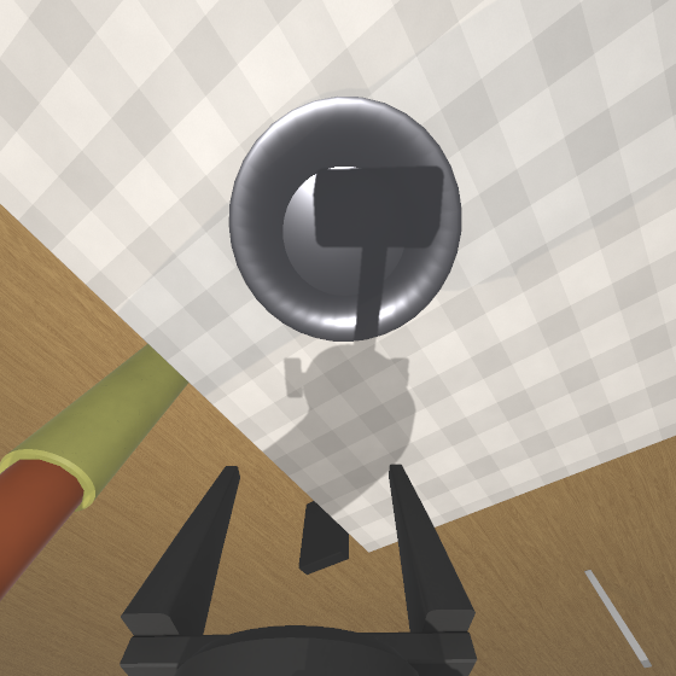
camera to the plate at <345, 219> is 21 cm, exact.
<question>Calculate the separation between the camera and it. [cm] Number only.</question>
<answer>21</answer>
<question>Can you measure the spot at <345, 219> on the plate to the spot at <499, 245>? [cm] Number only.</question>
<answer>11</answer>
